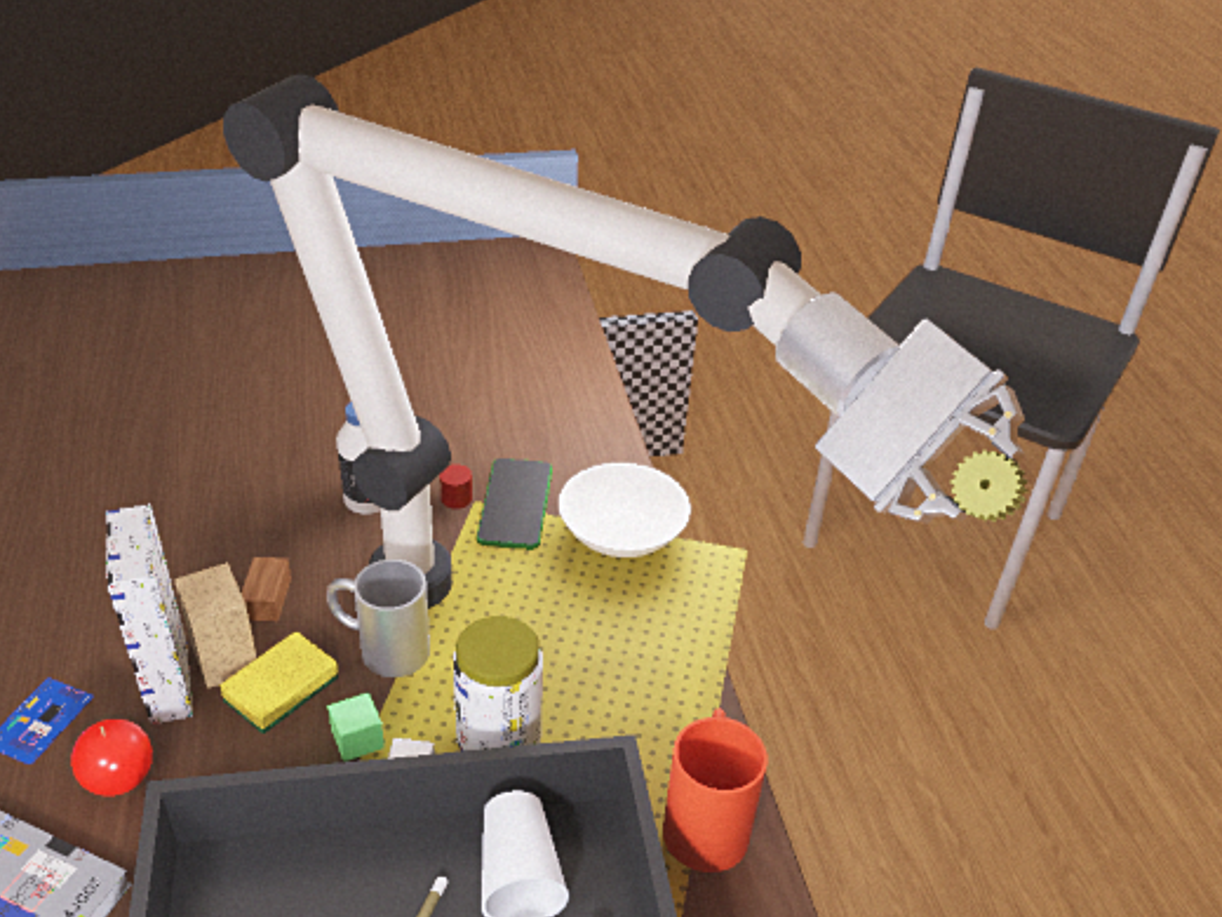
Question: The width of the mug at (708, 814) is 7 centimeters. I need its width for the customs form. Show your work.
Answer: True span ≈ 7.0 cm (your figure)
No estimate is needed, so the answer is 7.0 cm.
